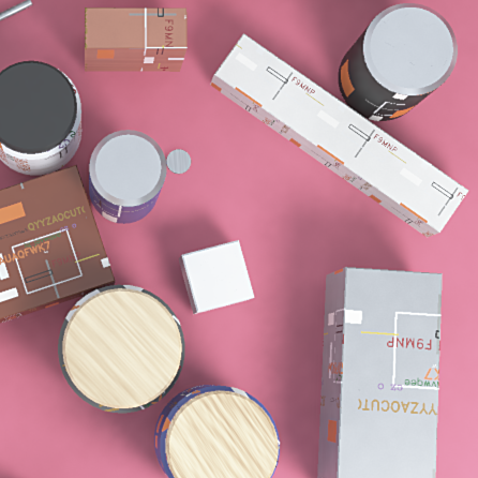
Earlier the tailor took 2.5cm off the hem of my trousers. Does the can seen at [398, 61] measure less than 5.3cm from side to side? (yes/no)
No
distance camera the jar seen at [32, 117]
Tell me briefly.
Approximately 110cm.
